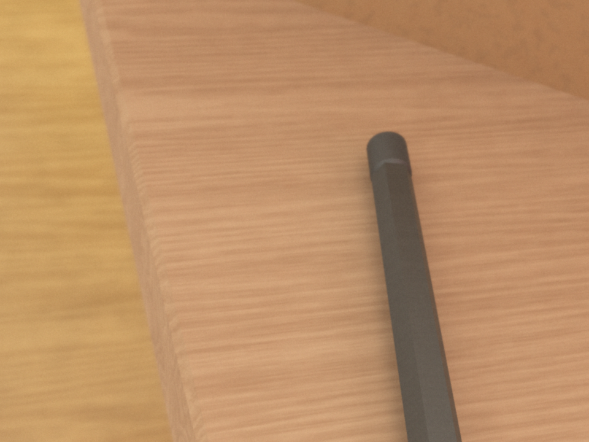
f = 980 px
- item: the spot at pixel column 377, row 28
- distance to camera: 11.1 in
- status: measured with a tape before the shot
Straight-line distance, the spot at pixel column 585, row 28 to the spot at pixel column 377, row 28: 2.3 in.
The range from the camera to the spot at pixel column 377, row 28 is 11.1 in.
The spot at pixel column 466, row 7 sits 10.5 in from the camera.
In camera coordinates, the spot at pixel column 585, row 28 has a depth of 10.1 in.
